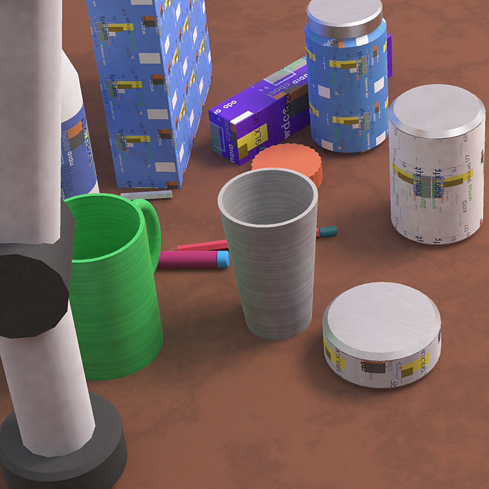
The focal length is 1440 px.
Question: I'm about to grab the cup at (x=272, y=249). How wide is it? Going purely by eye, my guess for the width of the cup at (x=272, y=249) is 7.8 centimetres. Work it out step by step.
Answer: Distance from the camera ≈ 103.8 cm
Endpoints: (230, 254), (314, 254)
Span in the image = 314 - 230 = 84 px
True span = distance from the camera × span in the image / focal length = 103.8 × 84 / 1440 = 6.1 cm
